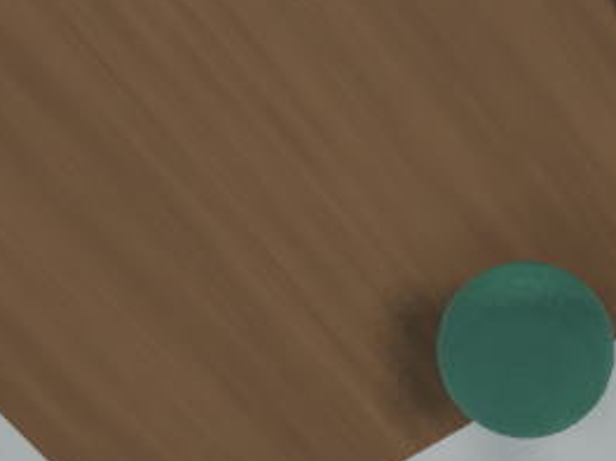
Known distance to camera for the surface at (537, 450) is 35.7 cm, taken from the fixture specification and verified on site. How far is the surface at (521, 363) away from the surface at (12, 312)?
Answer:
17.9 cm
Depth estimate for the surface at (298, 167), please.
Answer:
33 cm
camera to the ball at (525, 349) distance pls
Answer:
28.6 cm
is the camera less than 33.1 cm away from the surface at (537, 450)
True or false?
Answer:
false
